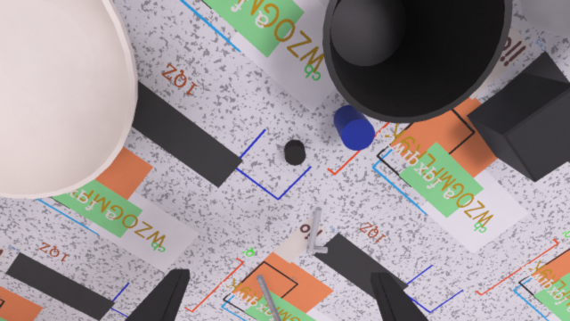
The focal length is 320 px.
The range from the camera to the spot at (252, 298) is 0.307 meters.
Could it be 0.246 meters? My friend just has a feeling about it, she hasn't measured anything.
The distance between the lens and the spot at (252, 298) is 0.307 meters.
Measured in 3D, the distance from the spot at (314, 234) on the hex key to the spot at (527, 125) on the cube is 0.165 meters.
